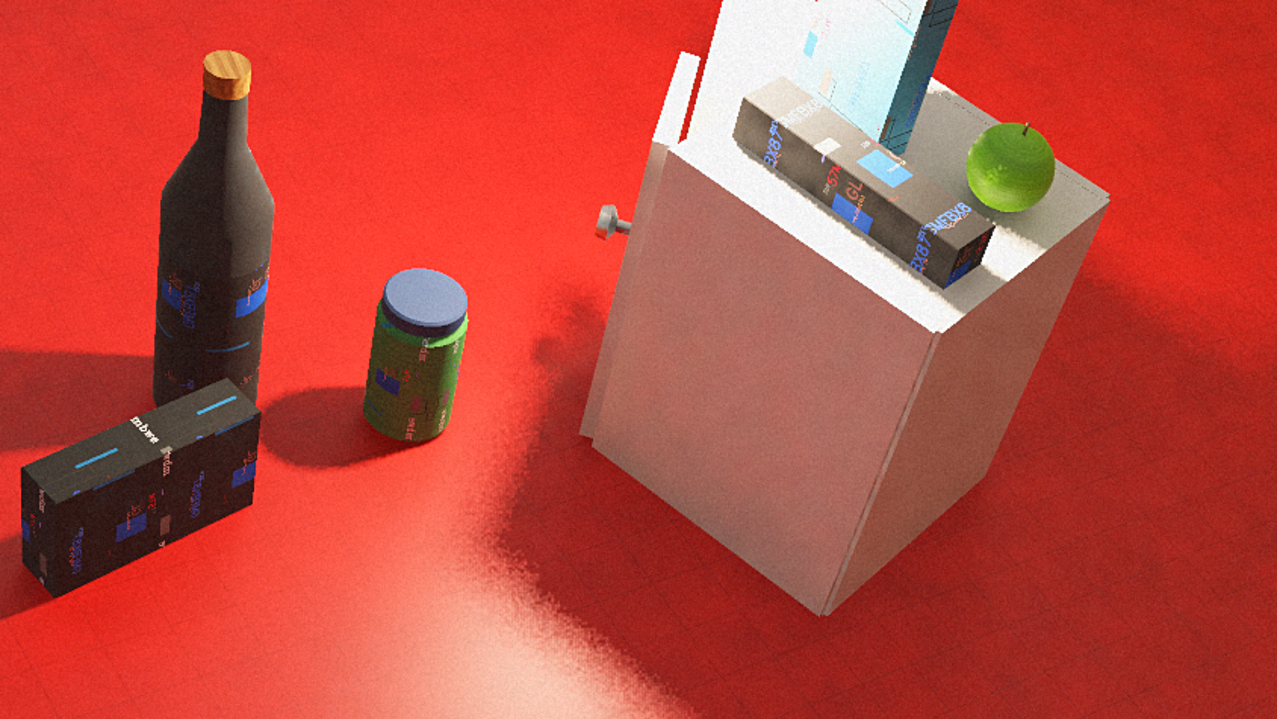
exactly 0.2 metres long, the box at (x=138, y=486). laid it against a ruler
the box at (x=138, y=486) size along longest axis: 0.2 metres
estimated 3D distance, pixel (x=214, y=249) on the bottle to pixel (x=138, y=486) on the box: 0.2 metres
